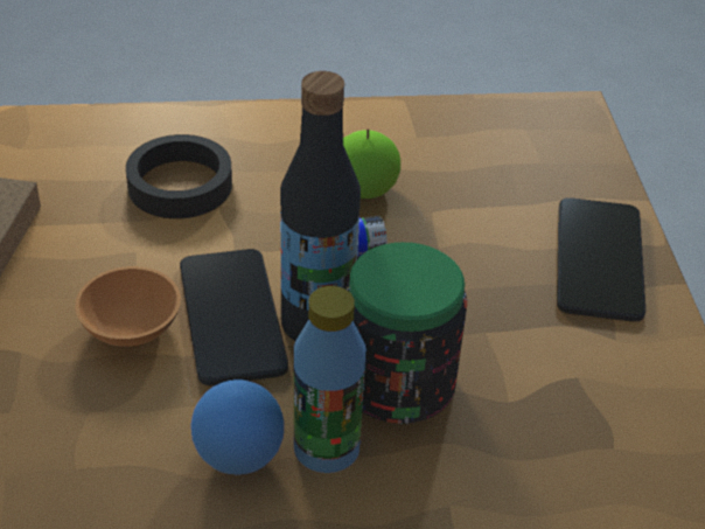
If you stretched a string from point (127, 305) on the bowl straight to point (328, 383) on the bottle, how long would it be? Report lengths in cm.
Around 25.1 centimeters
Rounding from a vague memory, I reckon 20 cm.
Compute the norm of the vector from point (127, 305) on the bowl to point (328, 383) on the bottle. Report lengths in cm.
Around 25.1 centimeters
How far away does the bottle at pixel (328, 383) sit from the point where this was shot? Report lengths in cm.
Around 78.8 centimeters
